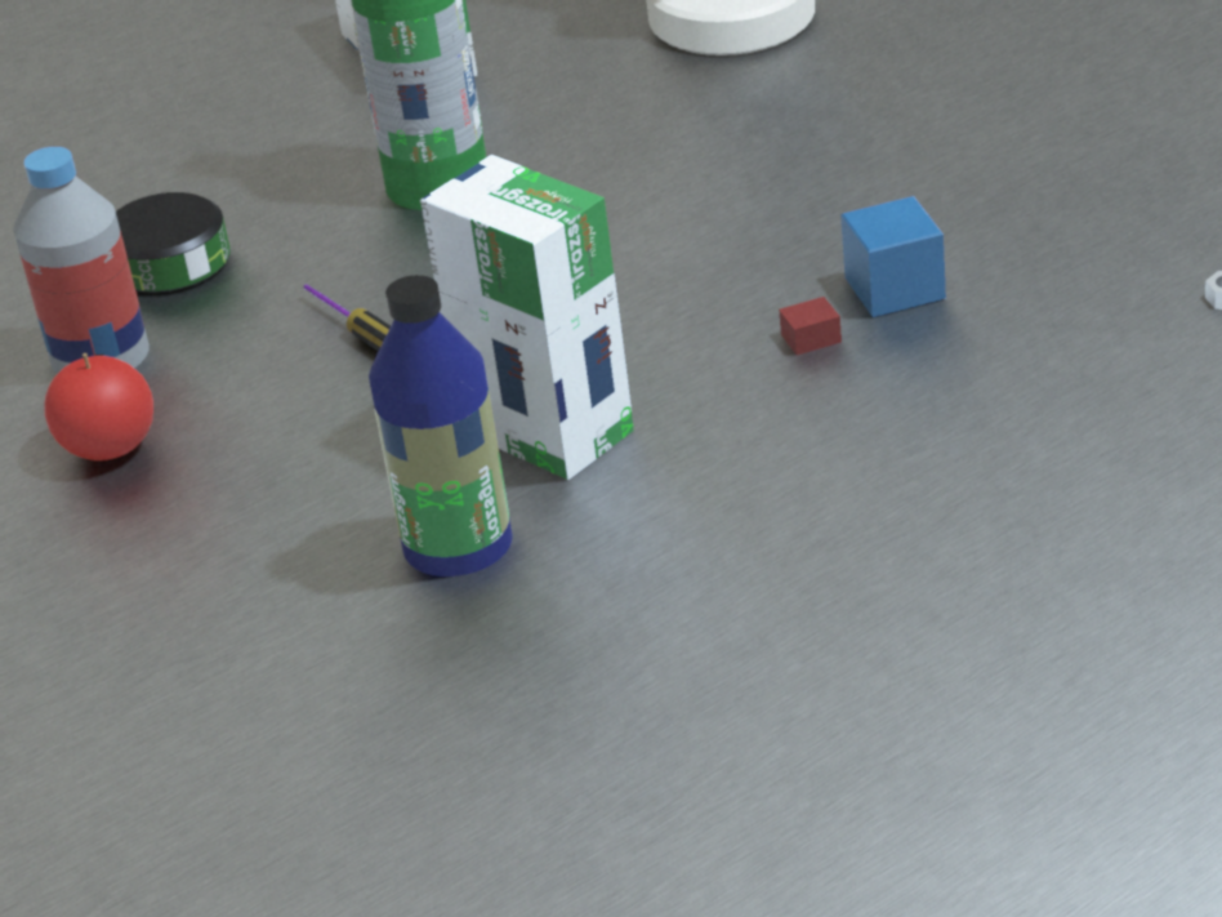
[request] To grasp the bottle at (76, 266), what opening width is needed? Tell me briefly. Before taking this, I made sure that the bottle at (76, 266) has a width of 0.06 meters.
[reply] 0.06 meters wide.
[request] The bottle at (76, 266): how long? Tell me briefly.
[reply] It's 0.13 meters long.
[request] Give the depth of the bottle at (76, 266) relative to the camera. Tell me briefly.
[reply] The camera is 1.68 meters from the bottle at (76, 266).
